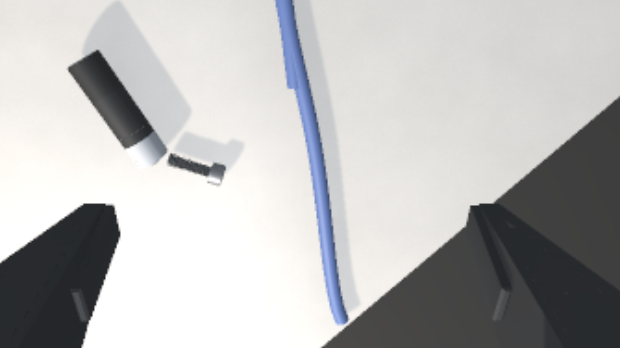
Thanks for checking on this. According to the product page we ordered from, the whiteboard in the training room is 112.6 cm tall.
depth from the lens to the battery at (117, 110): 22.3 cm
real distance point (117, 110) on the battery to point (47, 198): 6.3 cm
